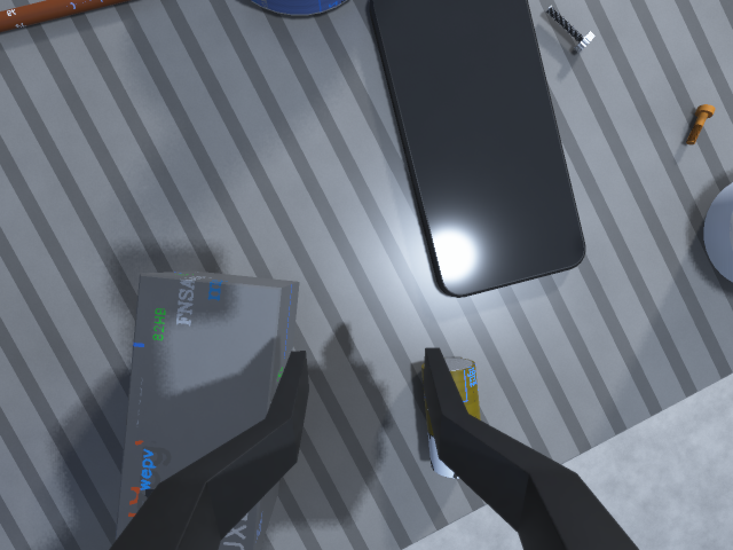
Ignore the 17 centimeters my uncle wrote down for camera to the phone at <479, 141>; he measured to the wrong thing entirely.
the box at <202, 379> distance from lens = 15.5 centimeters.
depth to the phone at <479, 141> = 20.4 centimeters.
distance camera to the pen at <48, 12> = 19.7 centimeters.
